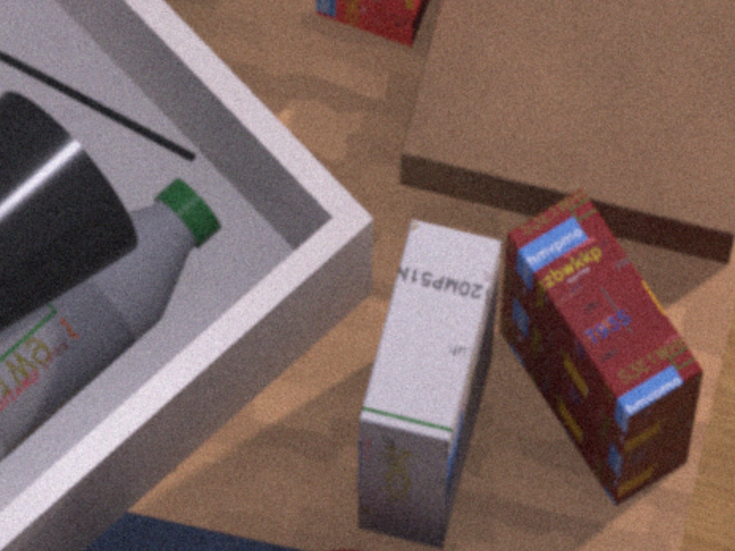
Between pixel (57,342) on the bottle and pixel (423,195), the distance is 19 centimetres.
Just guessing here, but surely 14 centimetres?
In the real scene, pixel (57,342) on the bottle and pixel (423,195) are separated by 19 centimetres, point to point.
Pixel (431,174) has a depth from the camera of 347 centimetres.
